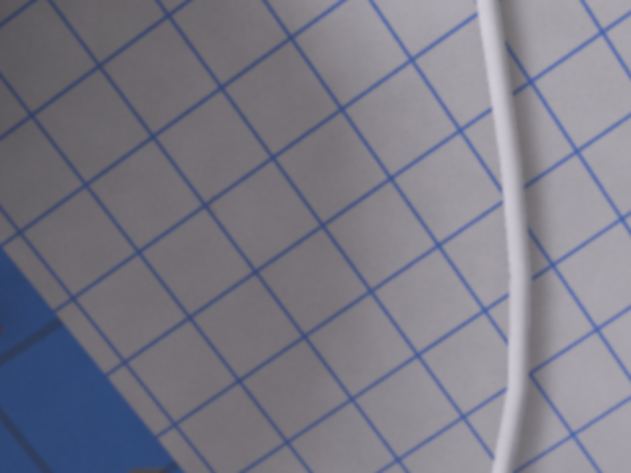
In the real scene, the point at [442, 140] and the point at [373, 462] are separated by 73 mm, point to point.
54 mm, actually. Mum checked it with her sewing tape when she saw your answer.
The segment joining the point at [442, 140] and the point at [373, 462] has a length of 54 mm.
